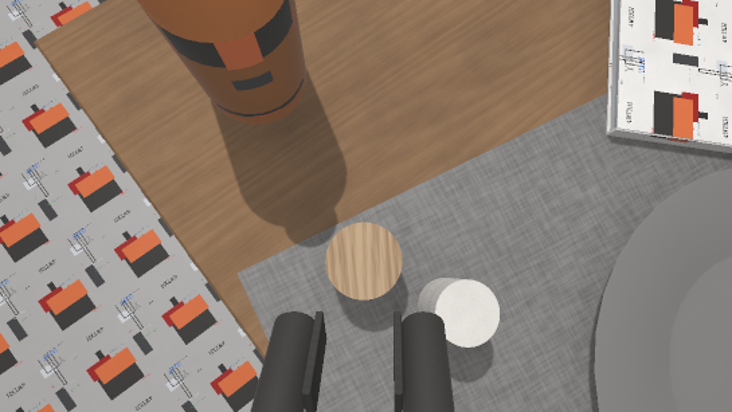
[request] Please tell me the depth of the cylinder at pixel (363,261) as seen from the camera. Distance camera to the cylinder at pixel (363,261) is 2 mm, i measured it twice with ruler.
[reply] About 241 mm, going by the photo. Is 2 mm a typo?
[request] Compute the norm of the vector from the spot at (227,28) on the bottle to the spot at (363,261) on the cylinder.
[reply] 128 mm.
